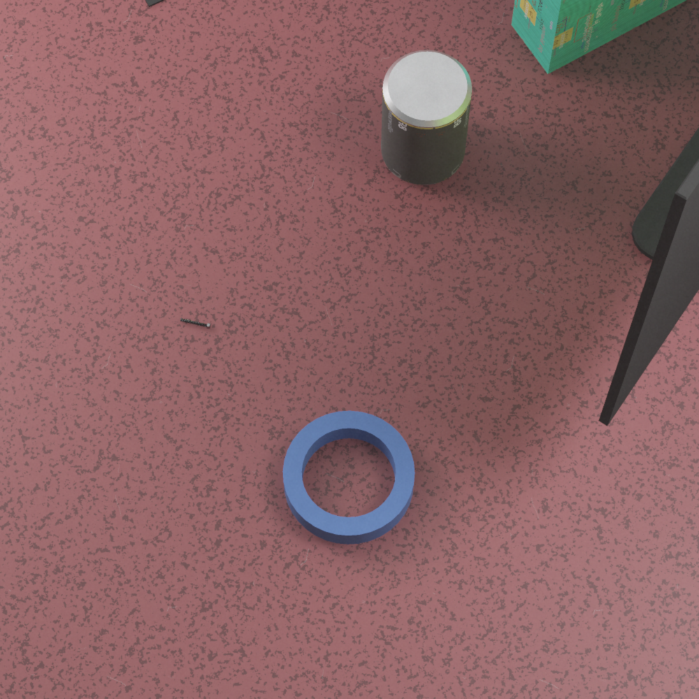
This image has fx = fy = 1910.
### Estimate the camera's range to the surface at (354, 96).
roughly 1.71 meters

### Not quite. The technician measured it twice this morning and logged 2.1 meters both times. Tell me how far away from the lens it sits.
2.1 meters

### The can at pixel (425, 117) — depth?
roughly 1.93 meters

